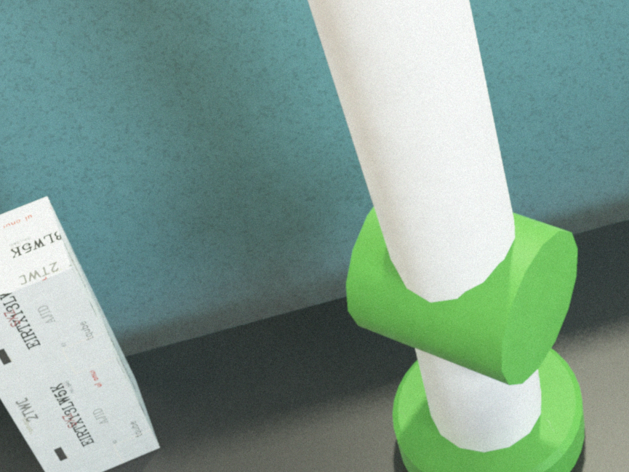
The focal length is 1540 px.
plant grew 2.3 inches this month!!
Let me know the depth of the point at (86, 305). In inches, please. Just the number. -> 37
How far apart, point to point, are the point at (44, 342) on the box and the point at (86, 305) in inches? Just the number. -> 1.5
